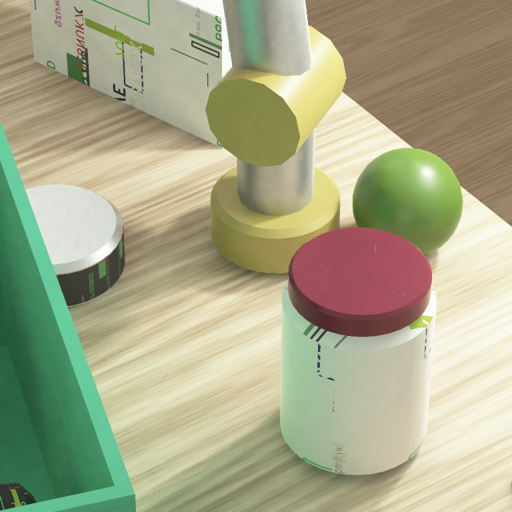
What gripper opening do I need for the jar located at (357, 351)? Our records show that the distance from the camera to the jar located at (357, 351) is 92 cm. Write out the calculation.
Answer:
Distance ≈ 92.0 cm (your figure)
Opposite edges: (280, 345), (432, 357)
Size in pixels = √((432 - 280)² + (357 - 345)²) = 152 px
Focal length ≈ 2050 px
True size = distance × size in pixels / focal length = 92.0 × 152 / 2050 = 6.8 cm
